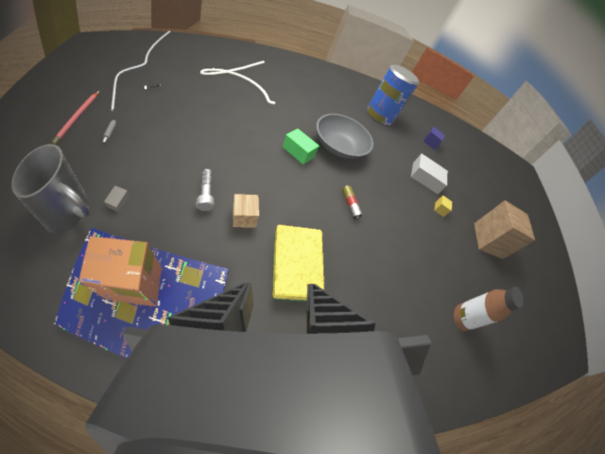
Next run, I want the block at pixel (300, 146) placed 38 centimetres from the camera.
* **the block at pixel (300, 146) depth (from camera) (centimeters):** 38.9
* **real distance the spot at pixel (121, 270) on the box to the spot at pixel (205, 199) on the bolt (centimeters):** 14.4
